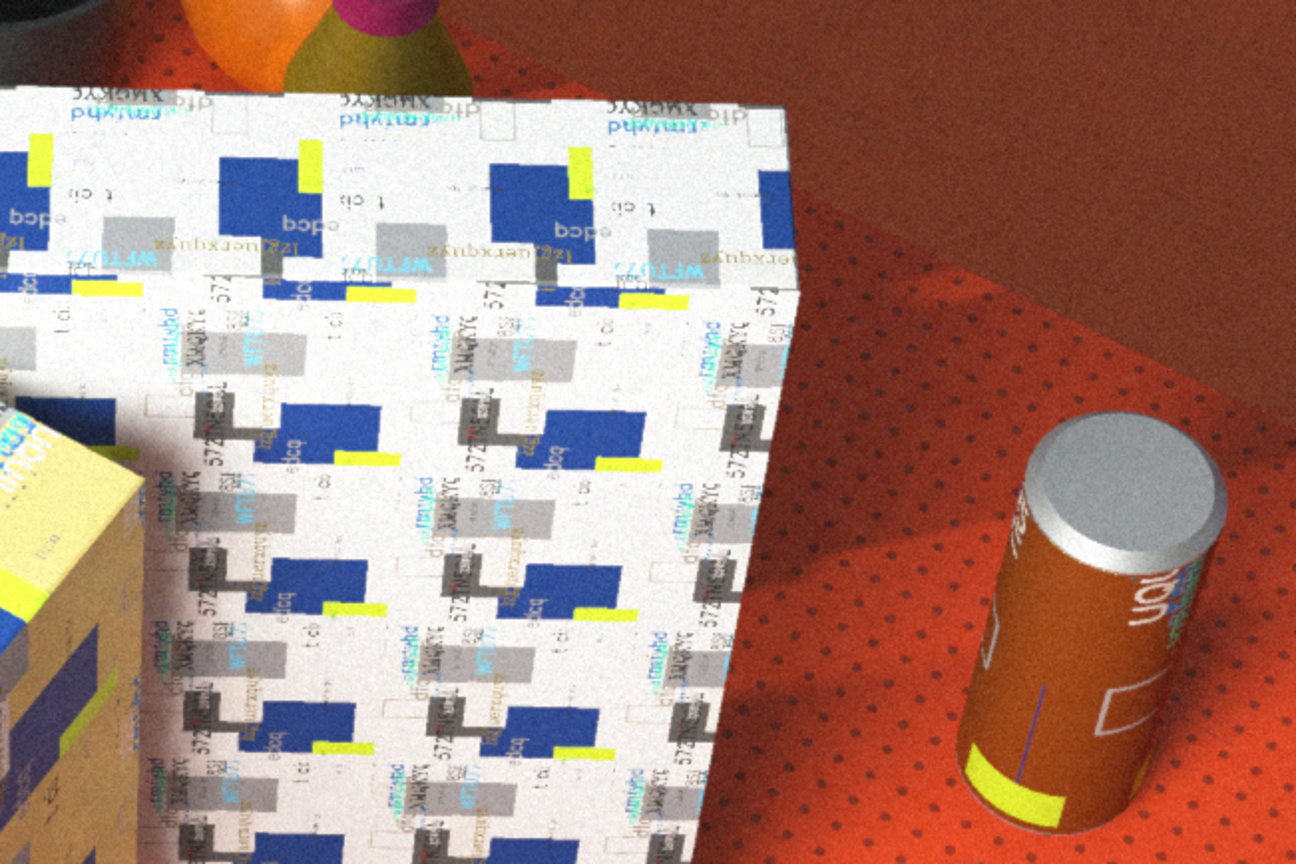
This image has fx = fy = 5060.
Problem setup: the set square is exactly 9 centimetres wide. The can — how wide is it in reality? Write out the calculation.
Depth ≈ 134.6 cm
Opposite edges: (994, 598), (1183, 648)
Span in pixels = √((1183 − 994)² + (648 − 598)²) = 196 px
Real span = depth × span in pixels / focal length = 134.6 × 196 / 5060 = 5.2 cm
